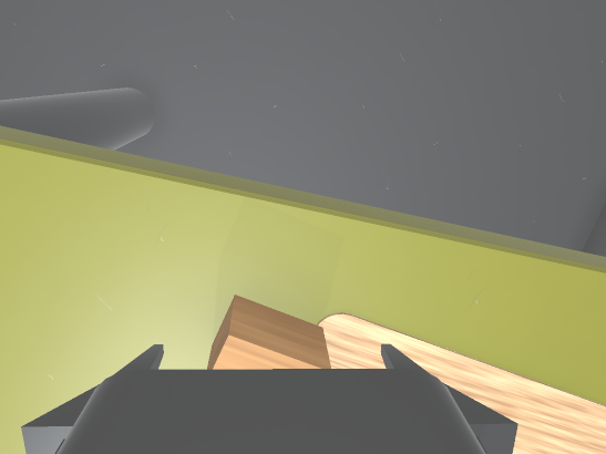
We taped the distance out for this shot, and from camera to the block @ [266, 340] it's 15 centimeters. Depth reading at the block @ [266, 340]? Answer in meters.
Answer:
0.15
